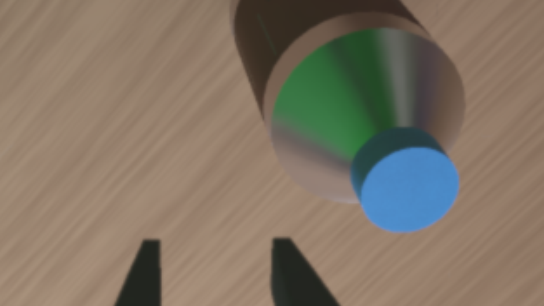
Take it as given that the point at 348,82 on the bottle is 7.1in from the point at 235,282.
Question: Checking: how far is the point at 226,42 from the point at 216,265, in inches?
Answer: Approximately 4.2in

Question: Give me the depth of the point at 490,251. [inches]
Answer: Approximately 16.9in

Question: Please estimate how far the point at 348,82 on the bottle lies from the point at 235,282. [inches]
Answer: 7.1in

